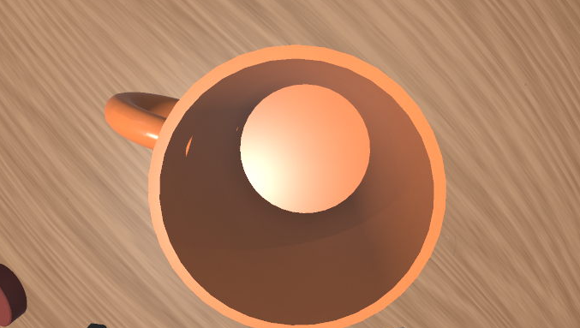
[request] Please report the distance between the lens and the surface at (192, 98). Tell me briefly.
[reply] 7.7 cm.
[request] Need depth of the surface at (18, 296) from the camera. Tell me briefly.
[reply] 20.2 cm, roughly.
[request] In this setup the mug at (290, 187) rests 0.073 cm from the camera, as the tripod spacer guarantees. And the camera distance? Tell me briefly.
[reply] 0.073 cm can't be right. It looks like about 17.9 cm.
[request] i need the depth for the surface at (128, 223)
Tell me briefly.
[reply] 19.4 cm, roughly.
